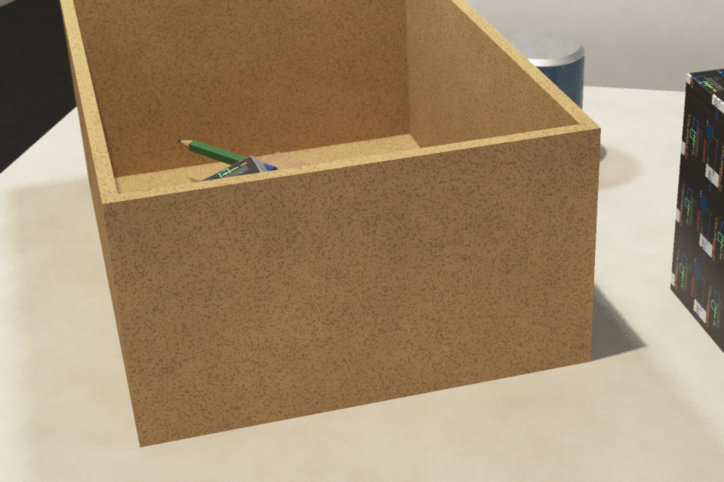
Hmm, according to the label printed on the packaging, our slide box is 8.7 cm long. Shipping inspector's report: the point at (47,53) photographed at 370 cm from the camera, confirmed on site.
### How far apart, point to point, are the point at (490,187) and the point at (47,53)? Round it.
Approx. 308 cm

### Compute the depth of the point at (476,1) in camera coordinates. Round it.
Approx. 142 cm

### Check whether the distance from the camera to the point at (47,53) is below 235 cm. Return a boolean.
False

